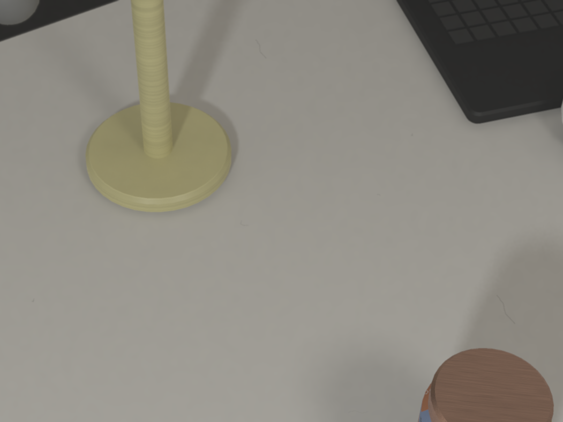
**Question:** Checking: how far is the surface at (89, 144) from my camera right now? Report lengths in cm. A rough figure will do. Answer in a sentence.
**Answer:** The z-distance from the camera to the surface at (89, 144) is 85 centimeters.

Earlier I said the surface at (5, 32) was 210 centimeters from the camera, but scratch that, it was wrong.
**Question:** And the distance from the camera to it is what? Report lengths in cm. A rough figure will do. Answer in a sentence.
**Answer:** The depth of the surface at (5, 32) is 207 centimeters.

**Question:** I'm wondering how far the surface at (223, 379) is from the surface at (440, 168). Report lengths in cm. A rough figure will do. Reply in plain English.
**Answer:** Straight-line distance, the surface at (440, 168) to the surface at (223, 379): 25 centimeters.

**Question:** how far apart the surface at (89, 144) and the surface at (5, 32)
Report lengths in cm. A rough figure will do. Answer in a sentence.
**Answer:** The segment joining the surface at (89, 144) and the surface at (5, 32) has a length of 130 centimeters.

